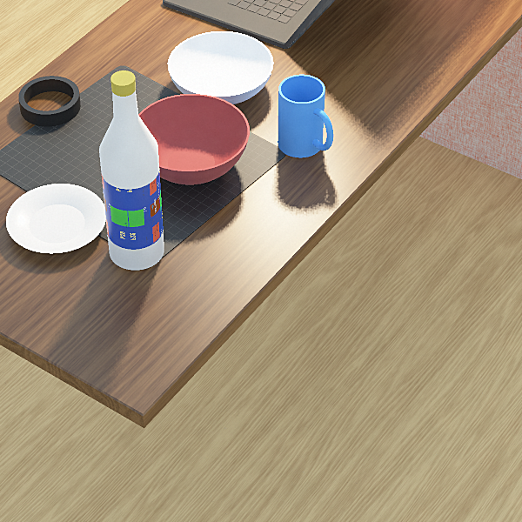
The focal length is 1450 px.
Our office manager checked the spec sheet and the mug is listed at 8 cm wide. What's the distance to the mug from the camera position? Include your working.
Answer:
Actual size ≈ 8.0 cm, as given
Edges: (278, 116), (327, 116)
Apparent size = 327 − 278 = 49 px
Depth = focal length × actual size ÷ apparent size = 1450 × 8.0 ÷ 49 = 236.7 cm
